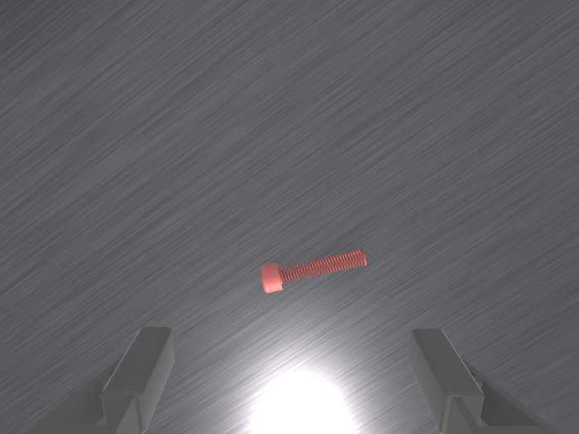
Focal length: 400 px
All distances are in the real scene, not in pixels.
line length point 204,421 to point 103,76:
0.173 meters
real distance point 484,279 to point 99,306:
0.185 meters
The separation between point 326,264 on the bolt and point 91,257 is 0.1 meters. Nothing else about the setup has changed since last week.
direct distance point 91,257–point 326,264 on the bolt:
0.1 meters
